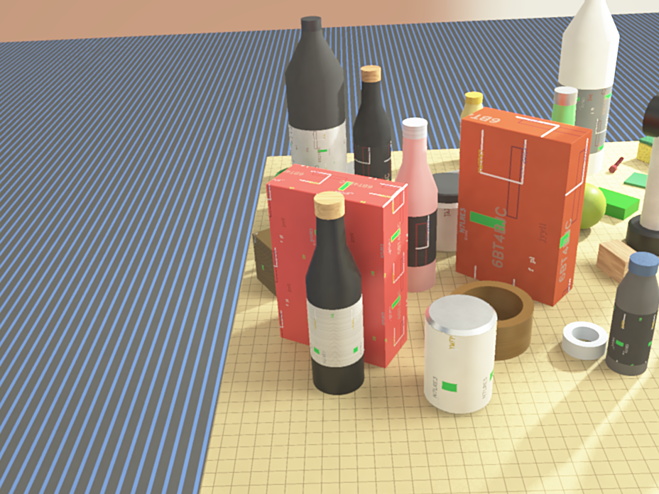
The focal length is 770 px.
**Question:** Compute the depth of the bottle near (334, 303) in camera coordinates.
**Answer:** Roughly 80.1 centimetres

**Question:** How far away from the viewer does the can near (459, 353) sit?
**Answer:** Roughly 78.1 centimetres

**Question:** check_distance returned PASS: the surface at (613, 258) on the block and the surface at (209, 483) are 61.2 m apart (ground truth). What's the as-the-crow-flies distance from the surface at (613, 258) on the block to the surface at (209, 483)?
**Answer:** It looks closer to 61.2 centimetres, so I'd double-check that 61.2 m.

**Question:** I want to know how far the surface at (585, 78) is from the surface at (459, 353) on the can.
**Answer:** Roughly 67.2 centimetres

